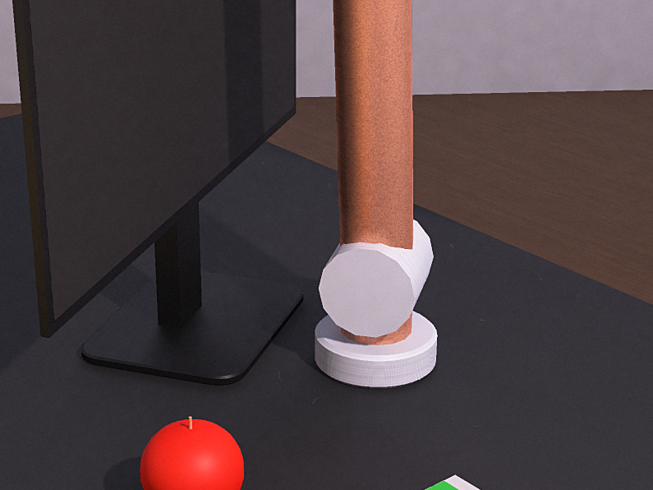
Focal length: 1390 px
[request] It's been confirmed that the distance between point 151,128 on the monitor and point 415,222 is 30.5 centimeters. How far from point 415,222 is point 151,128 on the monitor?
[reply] The direct distance between point 151,128 on the monitor and point 415,222 works out to 30.5 centimeters.
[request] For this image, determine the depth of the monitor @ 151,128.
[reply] The monitor @ 151,128 has a depth from the camera of 137.2 centimeters.
